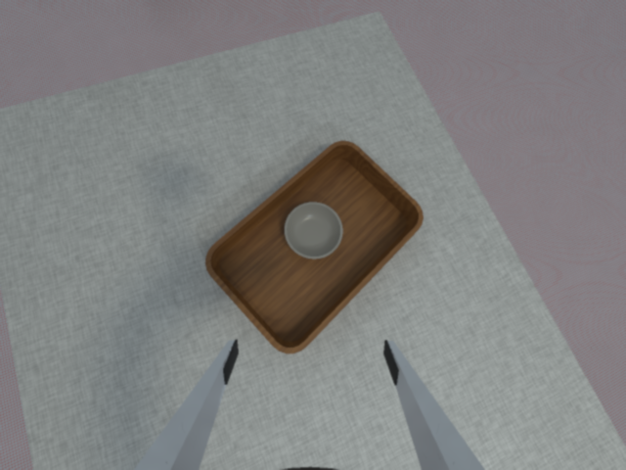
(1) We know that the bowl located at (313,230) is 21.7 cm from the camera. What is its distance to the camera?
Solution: 21.7 cm
